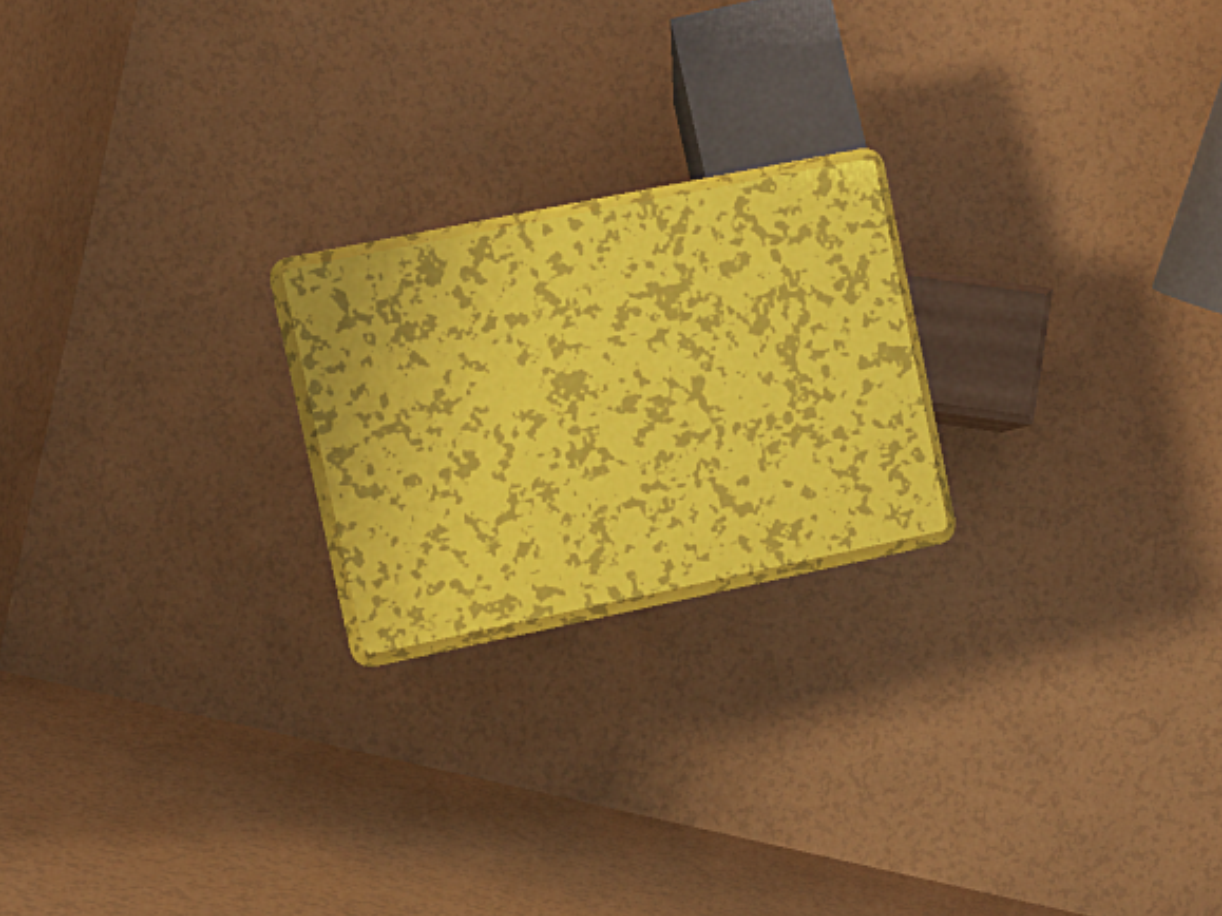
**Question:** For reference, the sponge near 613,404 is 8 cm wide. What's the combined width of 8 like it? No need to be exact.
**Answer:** 64 cm

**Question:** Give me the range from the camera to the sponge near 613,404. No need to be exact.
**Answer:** ~35 cm

